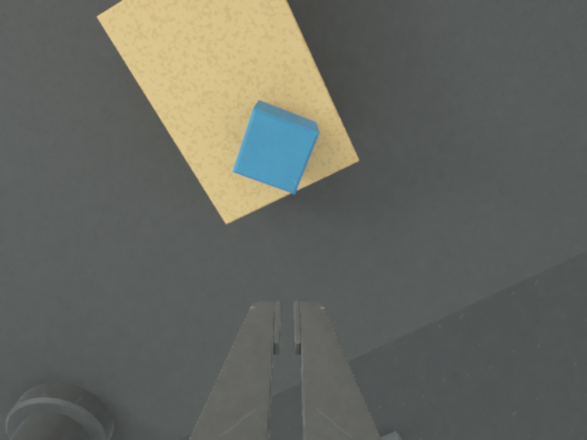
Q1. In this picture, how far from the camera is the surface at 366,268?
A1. approx. 32.4 cm

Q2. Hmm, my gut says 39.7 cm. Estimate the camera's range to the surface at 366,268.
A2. approx. 32.4 cm

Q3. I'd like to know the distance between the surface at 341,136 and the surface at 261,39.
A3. approx. 6.2 cm

